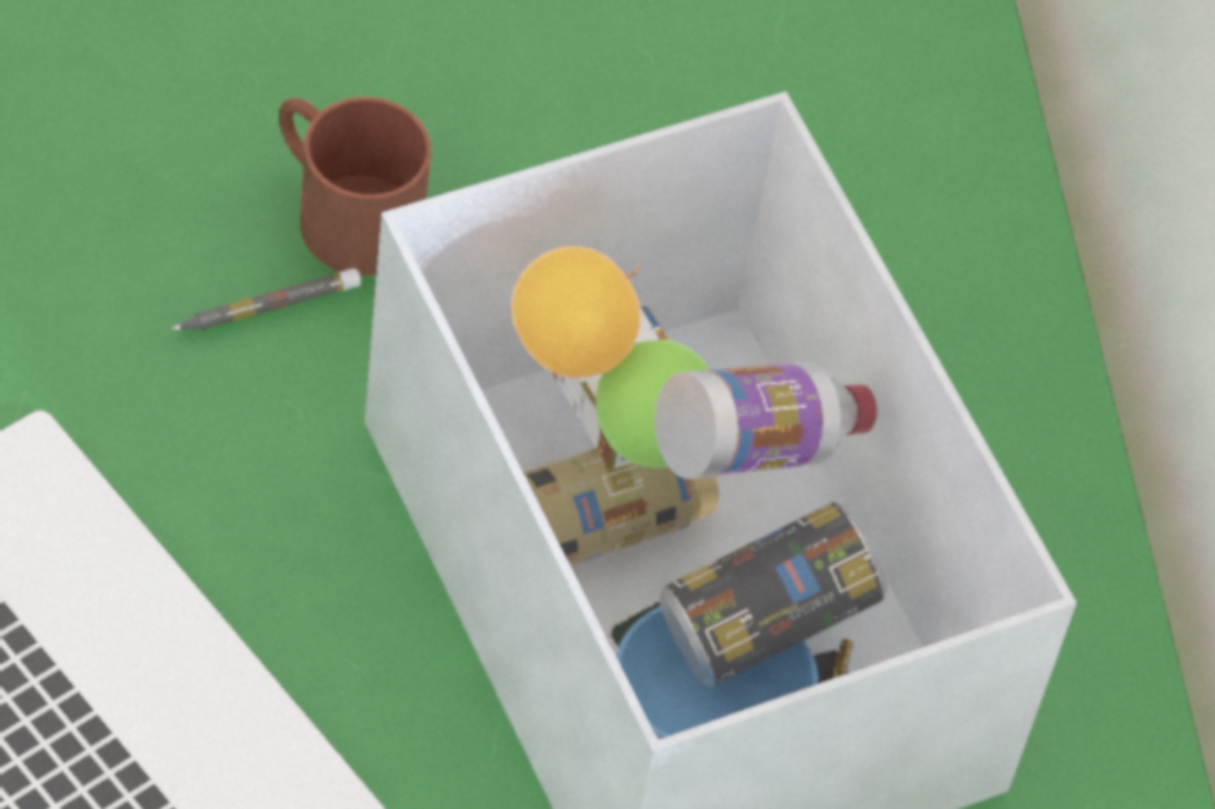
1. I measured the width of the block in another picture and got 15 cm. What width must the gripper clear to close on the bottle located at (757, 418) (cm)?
6 cm
